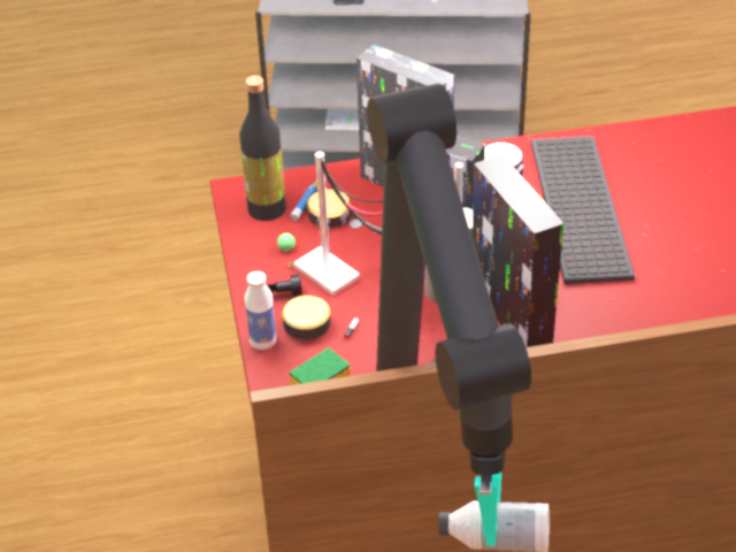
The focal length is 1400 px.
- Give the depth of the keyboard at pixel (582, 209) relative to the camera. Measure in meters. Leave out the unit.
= 2.7
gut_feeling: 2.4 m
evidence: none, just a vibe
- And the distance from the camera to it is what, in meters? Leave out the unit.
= 2.7
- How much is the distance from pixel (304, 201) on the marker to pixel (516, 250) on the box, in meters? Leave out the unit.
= 0.57
